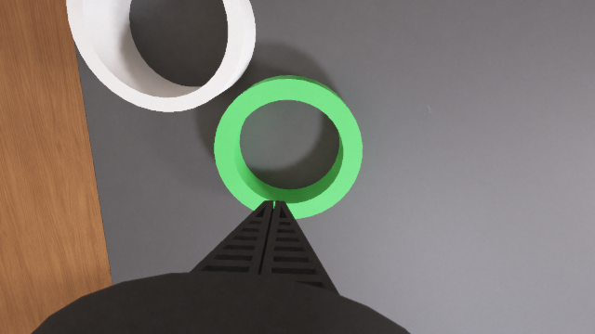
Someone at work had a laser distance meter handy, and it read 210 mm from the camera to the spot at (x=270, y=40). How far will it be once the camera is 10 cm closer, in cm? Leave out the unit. 11
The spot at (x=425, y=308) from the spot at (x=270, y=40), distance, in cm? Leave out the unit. 26.9
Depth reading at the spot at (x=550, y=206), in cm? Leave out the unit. 25.4
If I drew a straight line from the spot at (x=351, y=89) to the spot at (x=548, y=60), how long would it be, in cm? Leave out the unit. 13.3
